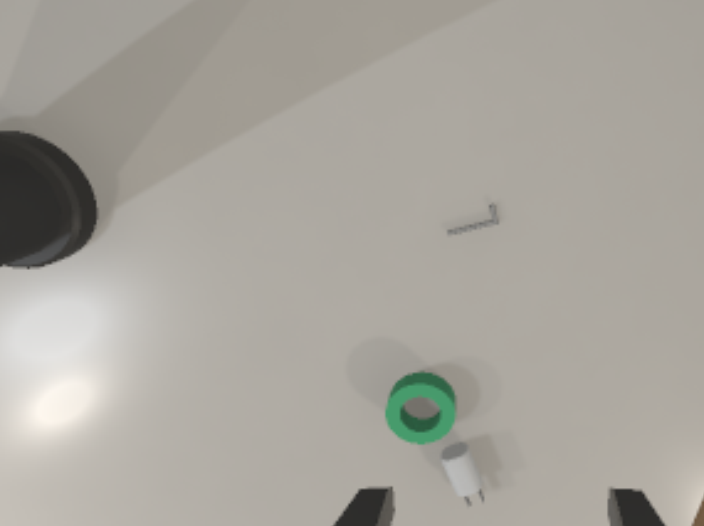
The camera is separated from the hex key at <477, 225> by 39.1 centimeters.
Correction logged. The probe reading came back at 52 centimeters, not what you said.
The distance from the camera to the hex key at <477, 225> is 52 centimeters.
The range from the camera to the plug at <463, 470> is 57.5 centimeters.
